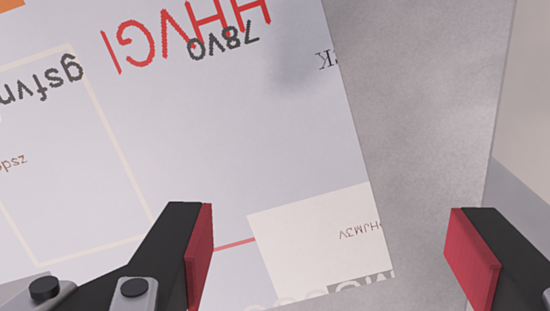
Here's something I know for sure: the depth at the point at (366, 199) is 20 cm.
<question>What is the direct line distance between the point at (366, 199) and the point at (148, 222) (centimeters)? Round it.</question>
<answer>10</answer>
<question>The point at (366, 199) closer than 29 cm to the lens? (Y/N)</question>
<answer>Y</answer>
